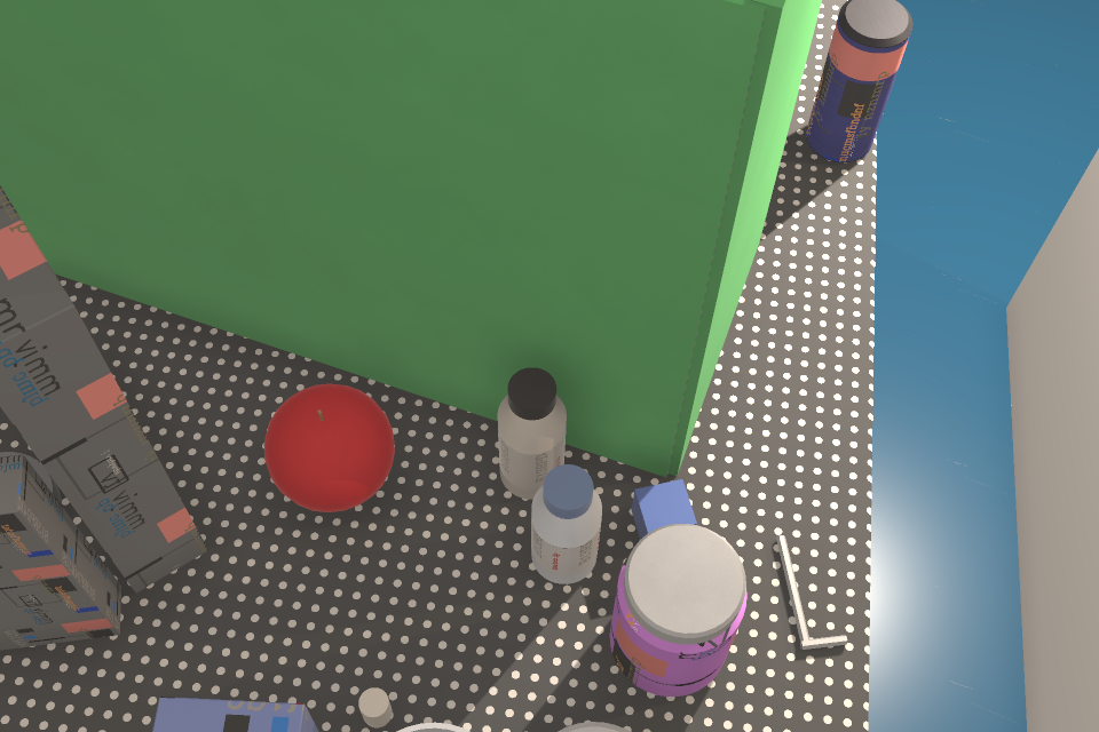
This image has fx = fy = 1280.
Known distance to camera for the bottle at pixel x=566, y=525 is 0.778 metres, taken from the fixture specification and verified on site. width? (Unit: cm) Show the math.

Depth: about 77.8 cm (given)
Edges: (531, 524), (600, 524)
Size in pixels = 600 - 531 = 69 px
Actual size = depth * size in pixels / focal length = 77.8 * 69 / 1280 = 4.2 cm
